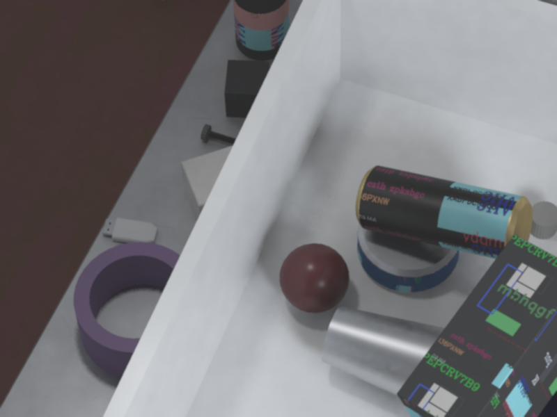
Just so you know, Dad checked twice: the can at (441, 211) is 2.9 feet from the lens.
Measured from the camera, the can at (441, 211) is 2.9 feet away.
